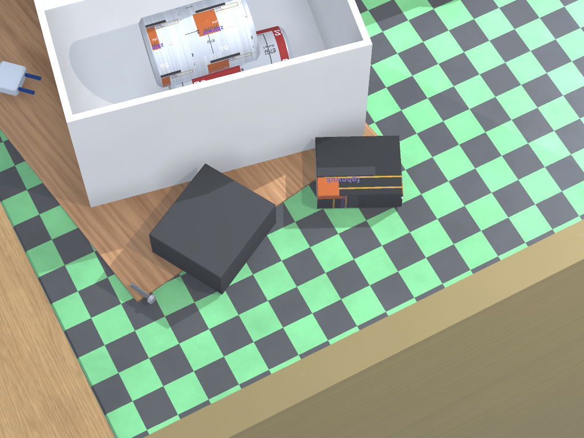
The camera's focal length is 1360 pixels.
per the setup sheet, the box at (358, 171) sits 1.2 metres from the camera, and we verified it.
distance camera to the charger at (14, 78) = 1.3 metres
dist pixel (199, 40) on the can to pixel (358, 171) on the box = 0.2 metres
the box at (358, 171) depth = 1.2 metres
